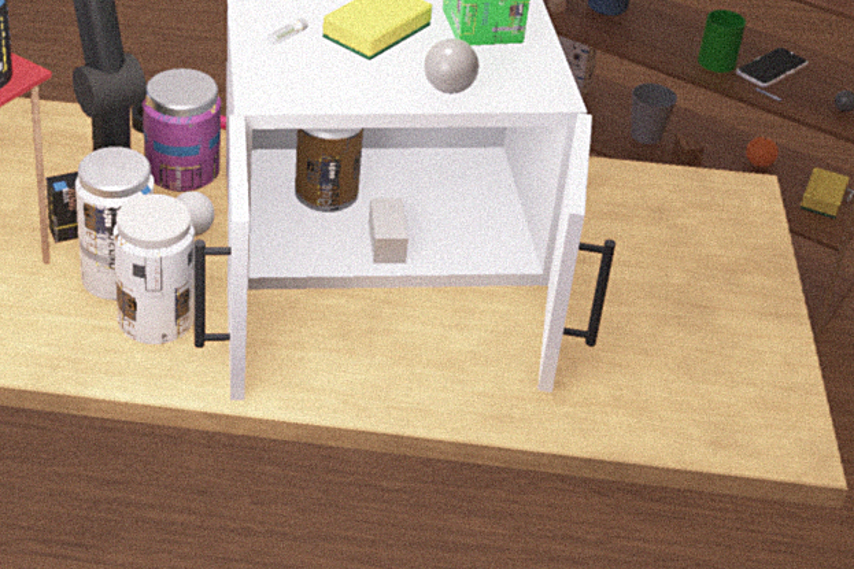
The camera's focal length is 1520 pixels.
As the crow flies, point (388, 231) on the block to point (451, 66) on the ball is 0.22 m.
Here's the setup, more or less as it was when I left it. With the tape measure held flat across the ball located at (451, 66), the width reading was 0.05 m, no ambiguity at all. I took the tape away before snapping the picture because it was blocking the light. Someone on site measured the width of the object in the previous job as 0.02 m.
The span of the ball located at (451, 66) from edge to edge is 0.05 m.
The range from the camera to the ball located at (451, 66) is 1.39 m.
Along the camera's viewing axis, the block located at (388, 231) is 1.51 m out.
